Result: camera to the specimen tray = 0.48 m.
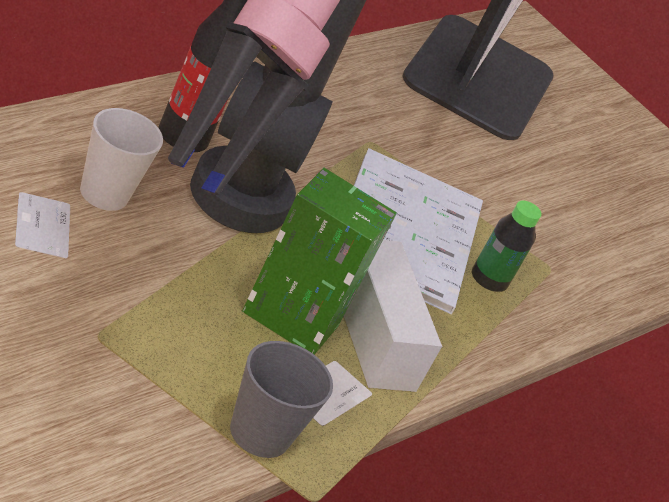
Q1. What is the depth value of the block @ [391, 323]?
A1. about 1.86 m

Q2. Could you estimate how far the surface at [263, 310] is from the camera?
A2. about 1.89 m

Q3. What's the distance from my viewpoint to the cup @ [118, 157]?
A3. about 1.89 m

